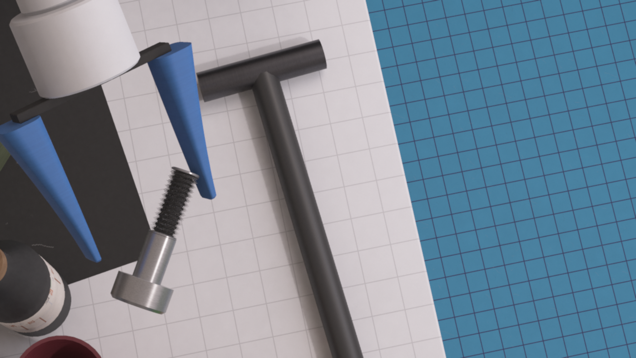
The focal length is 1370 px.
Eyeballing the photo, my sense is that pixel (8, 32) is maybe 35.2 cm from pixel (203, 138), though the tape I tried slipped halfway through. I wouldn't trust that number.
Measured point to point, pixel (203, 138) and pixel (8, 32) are 38.1 cm apart.
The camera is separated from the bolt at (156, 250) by 88.1 cm.
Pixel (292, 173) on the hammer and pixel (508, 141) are 97.9 cm apart.
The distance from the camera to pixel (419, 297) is 116.6 cm.
